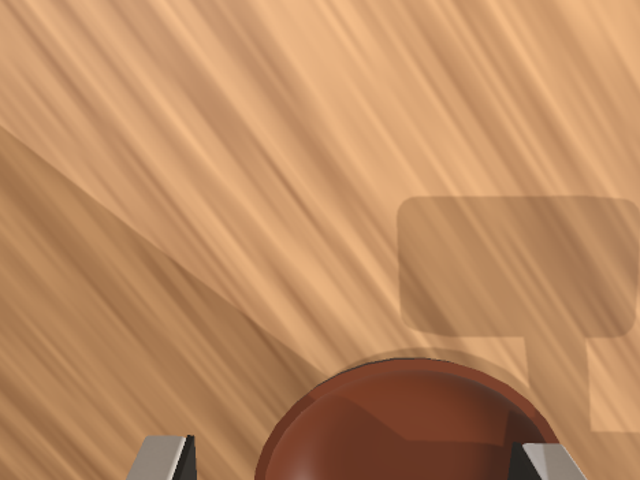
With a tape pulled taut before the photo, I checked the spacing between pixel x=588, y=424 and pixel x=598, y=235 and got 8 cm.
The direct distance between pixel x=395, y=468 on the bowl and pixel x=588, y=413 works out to 8.2 cm.
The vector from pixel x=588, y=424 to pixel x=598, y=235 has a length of 8 cm.
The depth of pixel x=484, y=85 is 18.9 cm.
